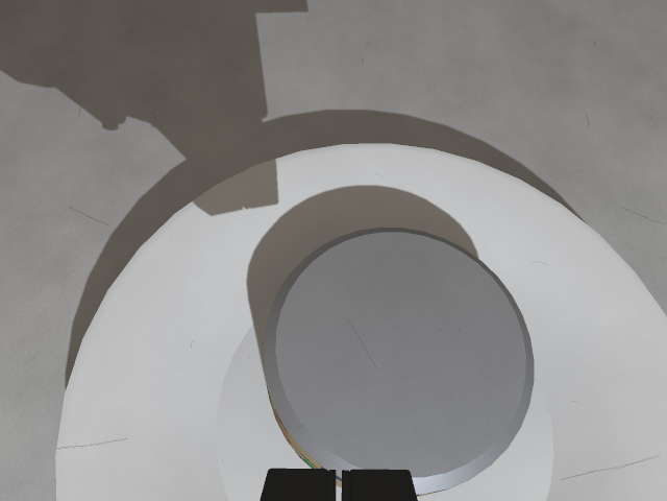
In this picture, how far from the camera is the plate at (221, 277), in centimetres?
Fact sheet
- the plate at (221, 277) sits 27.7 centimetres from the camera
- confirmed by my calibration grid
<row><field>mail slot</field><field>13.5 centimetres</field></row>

27.7

